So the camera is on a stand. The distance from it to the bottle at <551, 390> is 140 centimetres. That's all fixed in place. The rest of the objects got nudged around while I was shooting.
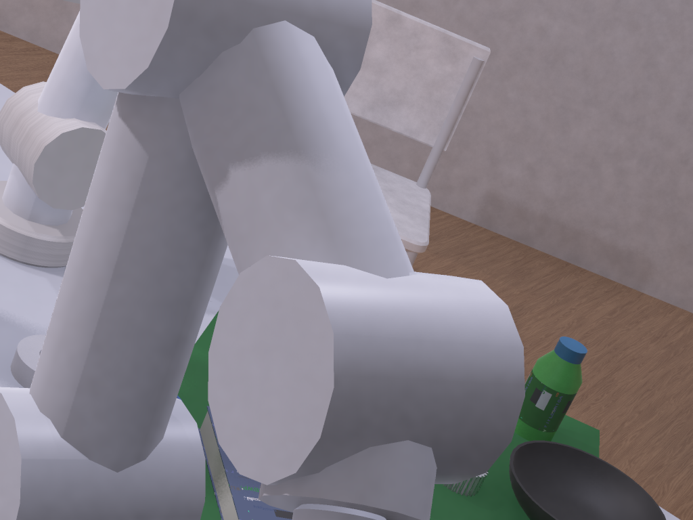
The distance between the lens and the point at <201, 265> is 79 centimetres.
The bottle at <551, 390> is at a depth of 140 centimetres.
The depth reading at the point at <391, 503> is 66 centimetres.
